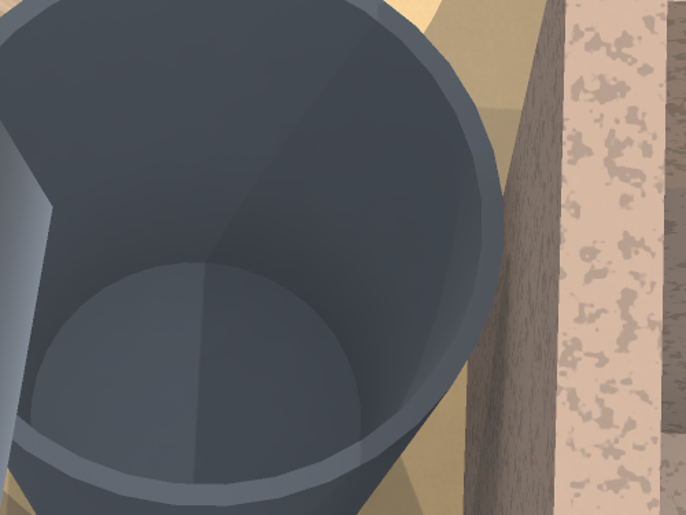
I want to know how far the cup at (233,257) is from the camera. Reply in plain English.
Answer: Depth: 0.689 m.
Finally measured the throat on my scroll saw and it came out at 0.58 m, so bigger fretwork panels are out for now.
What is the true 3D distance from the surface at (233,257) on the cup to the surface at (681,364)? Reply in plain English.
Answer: ~0.077 m
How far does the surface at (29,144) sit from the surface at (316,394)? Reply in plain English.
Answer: Roughly 0.075 m in a straight line.
